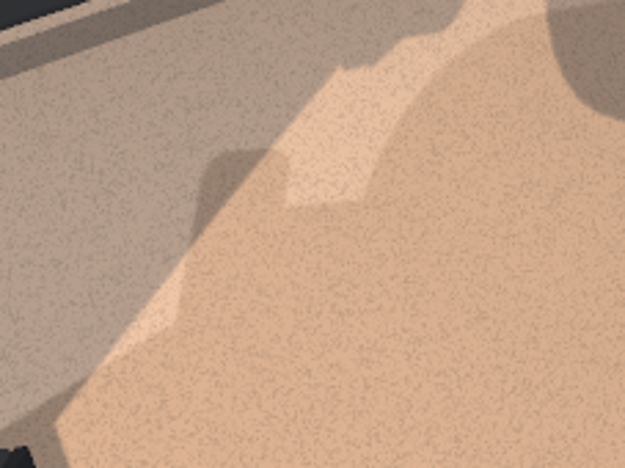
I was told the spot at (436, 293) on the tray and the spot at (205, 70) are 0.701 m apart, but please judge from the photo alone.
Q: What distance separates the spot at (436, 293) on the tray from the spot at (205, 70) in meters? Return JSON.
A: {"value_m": 0.09}
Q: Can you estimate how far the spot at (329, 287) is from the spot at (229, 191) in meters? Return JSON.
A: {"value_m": 0.038}
